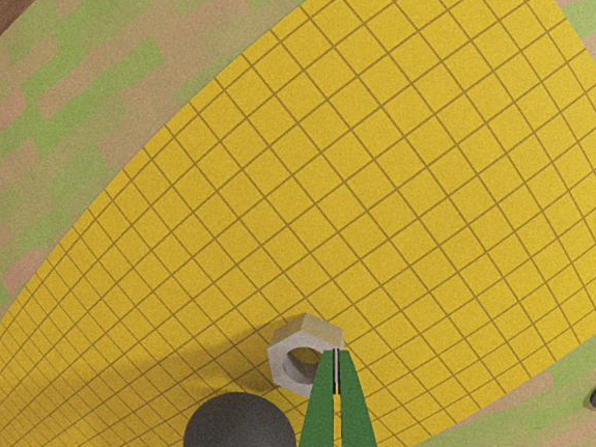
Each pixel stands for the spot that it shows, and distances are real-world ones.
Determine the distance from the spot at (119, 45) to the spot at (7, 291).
0.2 m
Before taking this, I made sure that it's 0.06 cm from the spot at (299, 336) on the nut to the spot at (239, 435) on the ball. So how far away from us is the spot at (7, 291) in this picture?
0.27 m
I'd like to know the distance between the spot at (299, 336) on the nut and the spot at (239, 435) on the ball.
It looks closer to 0.06 m, so I'd double-check that 0.06 cm.
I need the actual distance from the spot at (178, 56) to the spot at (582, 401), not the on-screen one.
0.32 m
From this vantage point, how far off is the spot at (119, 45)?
0.21 m
